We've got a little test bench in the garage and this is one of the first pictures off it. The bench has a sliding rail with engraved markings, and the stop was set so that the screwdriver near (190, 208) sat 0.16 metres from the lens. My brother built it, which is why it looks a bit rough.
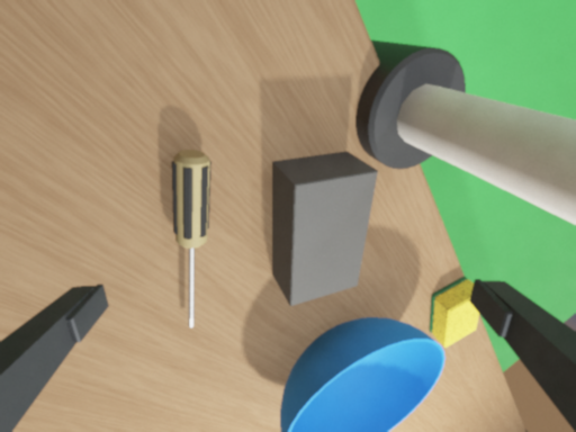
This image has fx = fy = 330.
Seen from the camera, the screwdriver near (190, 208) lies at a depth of 0.16 metres.
